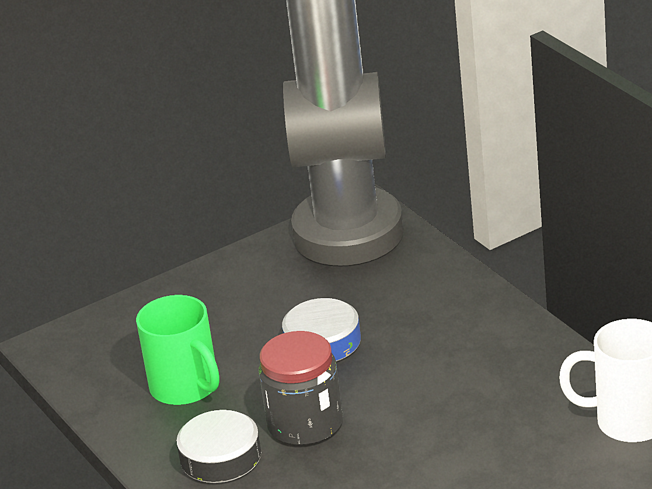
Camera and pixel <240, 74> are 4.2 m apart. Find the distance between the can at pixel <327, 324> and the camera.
Depth: 2.15 m.

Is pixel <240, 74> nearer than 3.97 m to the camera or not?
no

